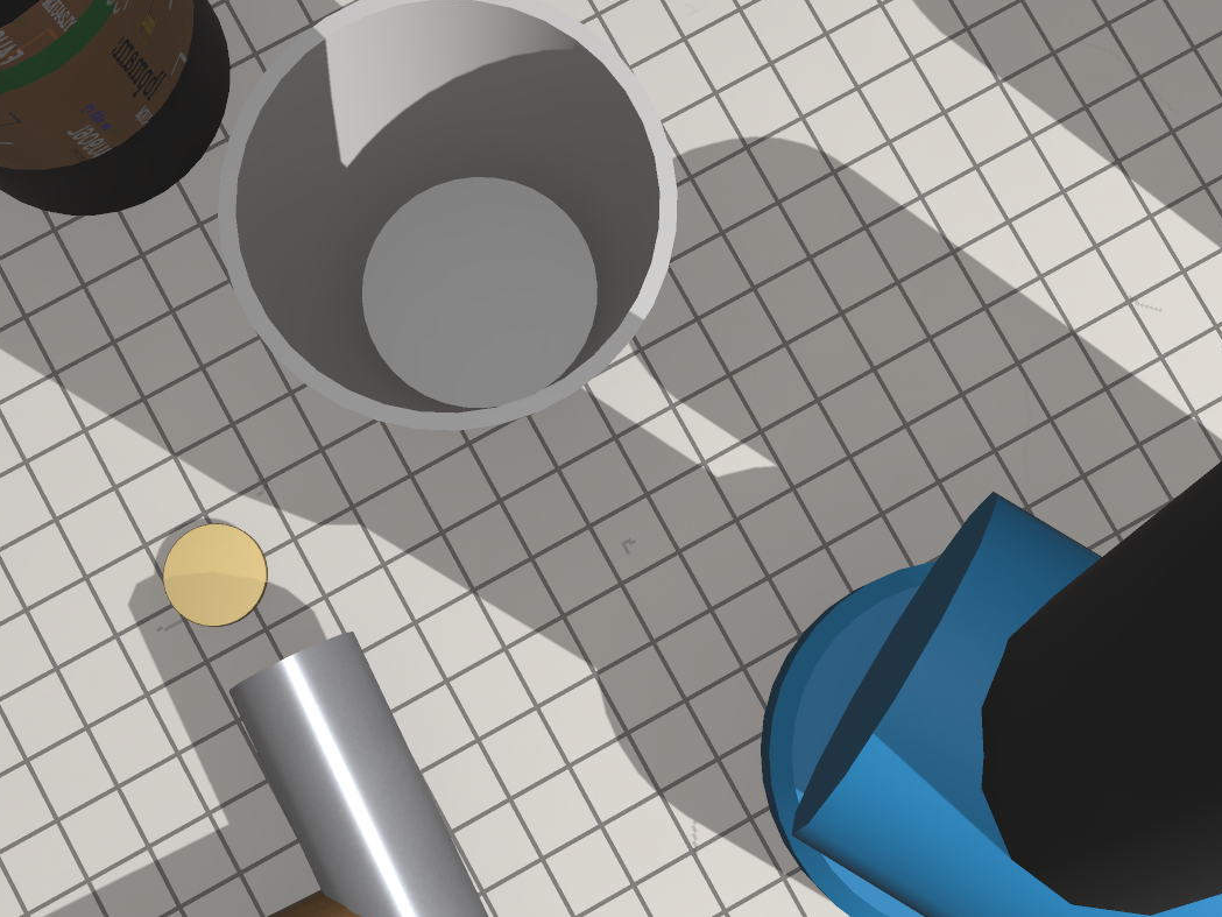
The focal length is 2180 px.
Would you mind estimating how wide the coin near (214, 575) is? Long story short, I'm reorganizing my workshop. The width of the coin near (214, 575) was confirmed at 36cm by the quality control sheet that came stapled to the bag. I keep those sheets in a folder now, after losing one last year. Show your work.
36cm can't be right, so I'll go by the picture.
Distance from the camera ≈ 44.4 cm
Endpoints: (163, 575), (267, 575)
Size in pixels = 267 − 163 = 104 px
Real size = distance from the camera × size in pixels ÷ focal length = 44.4 × 104 ÷ 2180 = 2.1 cm
